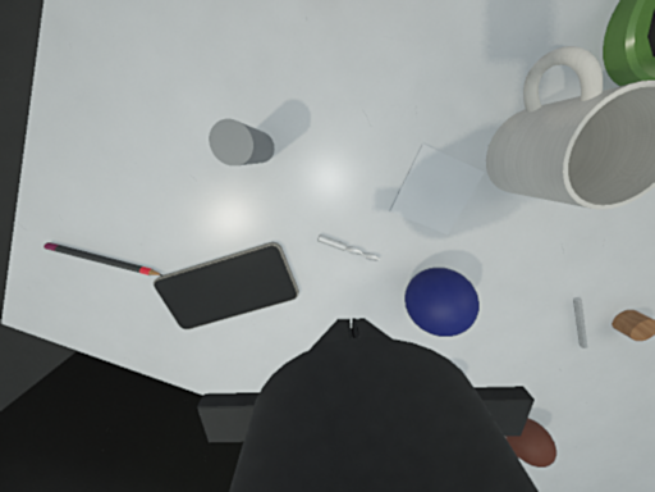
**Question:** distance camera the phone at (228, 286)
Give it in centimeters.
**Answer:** 27.2 cm.

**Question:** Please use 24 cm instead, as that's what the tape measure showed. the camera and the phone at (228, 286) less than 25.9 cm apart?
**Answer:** Yes.

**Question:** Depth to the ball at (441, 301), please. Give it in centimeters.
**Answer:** 19.4 cm.

